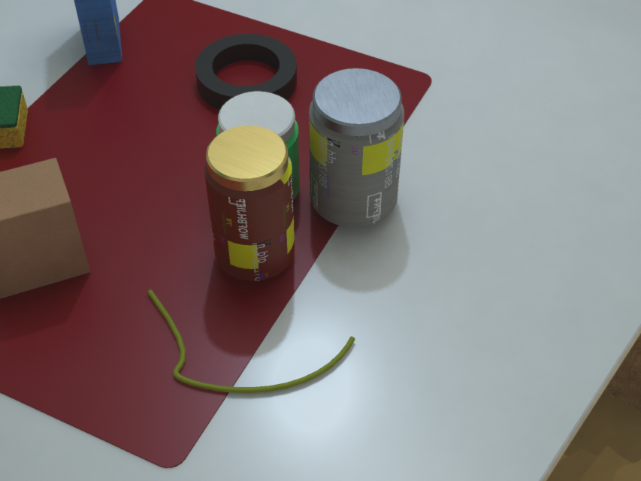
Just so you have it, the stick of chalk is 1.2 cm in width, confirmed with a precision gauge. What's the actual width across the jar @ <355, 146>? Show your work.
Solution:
Distance ≈ 90.9 cm
Edge pixels: (309, 147), (401, 147)
Span in the image = 401 - 309 = 92 px
Focal length ≈ 970 px
True span = distance · span in the image / focal length = 90.9 · 92 / 970 = 8.6 cm
